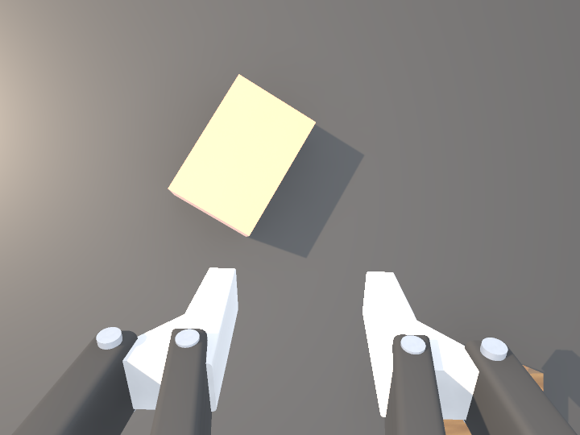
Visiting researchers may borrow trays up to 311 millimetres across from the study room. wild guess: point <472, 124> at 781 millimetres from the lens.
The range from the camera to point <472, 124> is 228 millimetres.
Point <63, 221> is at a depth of 196 millimetres.
